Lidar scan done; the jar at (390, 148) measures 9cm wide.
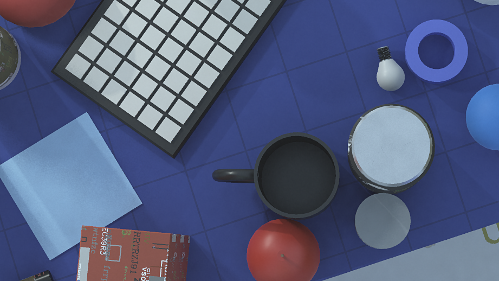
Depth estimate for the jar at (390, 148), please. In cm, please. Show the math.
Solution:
Actual span ≈ 9.0 cm, as given
Edge pixels: (348, 145), (433, 152)
Apparent span = √((433 - 348)² + (152 - 145)²) = 85 px
Focal length ≈ 2030 px
Distance from the camera = focal length × actual span / apparent span = 2030 × 9.0 / 85 = 214.9 cm
